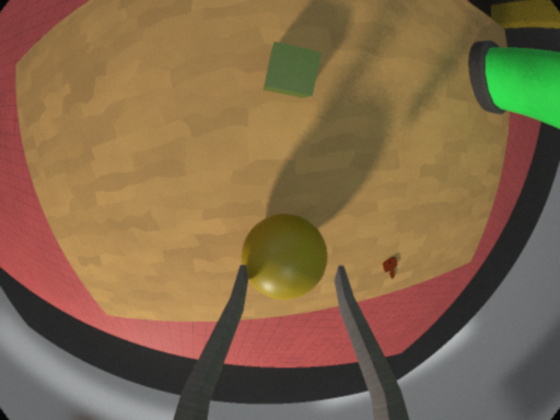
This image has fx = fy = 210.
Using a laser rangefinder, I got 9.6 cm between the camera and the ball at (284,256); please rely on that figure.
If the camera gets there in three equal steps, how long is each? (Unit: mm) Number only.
32
